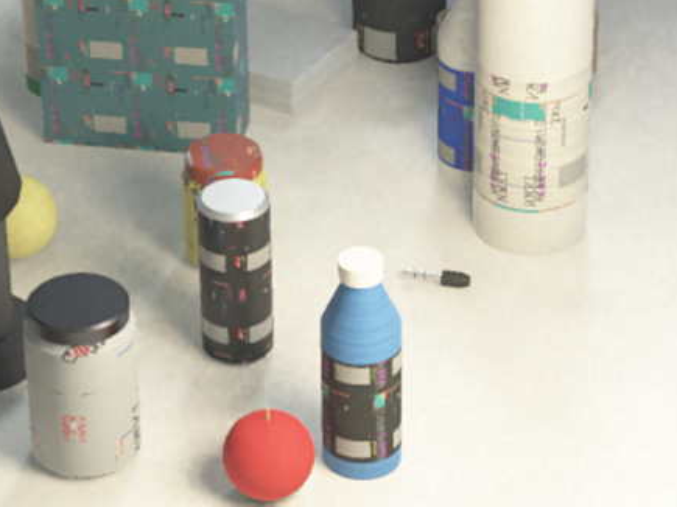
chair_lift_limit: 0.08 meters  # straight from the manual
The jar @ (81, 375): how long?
Around 0.14 meters
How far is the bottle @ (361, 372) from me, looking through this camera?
Around 2.08 meters
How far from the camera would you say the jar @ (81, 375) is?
Around 2.09 meters
